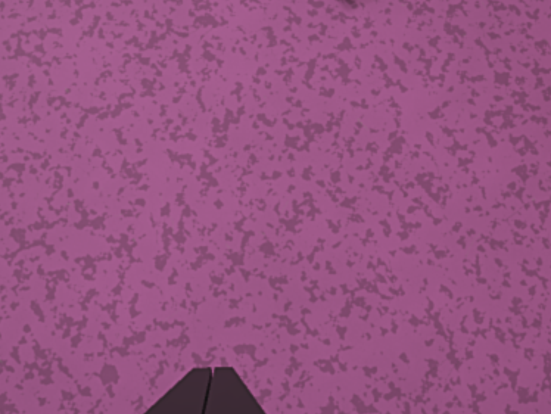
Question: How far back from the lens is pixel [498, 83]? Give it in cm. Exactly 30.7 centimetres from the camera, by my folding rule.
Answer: 30.7 centimetres

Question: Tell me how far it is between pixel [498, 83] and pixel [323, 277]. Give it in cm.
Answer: 11.8 centimetres

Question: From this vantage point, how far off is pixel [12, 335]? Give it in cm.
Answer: 25.6 centimetres

